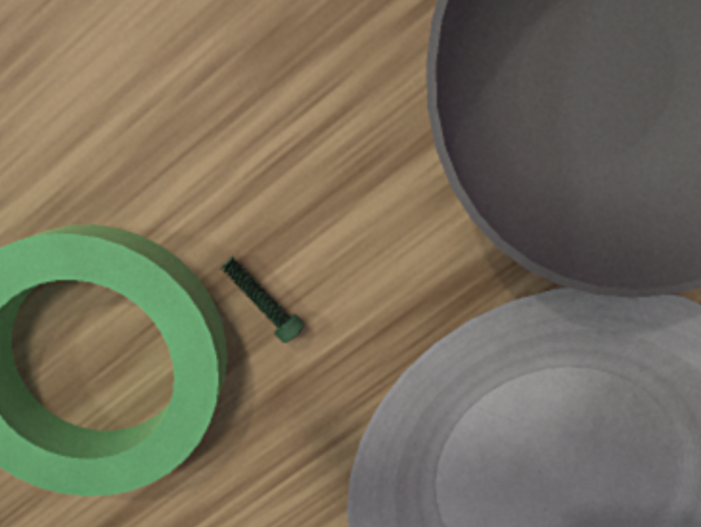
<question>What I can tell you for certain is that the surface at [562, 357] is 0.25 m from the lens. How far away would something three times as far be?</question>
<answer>0.75 m.</answer>
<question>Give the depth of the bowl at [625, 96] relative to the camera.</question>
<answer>0.231 m.</answer>
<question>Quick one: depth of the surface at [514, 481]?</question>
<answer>0.264 m.</answer>
